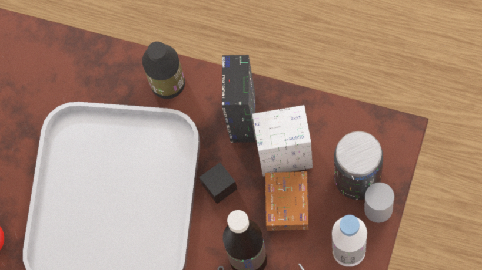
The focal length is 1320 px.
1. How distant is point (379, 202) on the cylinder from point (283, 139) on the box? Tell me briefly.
From point (283, 139) on the box to point (379, 202) on the cylinder it is 18 centimetres.
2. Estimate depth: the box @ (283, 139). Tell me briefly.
The box @ (283, 139) sits 206 centimetres from the camera.
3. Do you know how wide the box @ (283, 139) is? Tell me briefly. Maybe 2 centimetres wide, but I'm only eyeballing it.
Width-wise, the box @ (283, 139) comes in at 8 centimetres.
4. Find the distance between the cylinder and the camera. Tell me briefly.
Measured from the camera, the cylinder is 209 centimetres away.
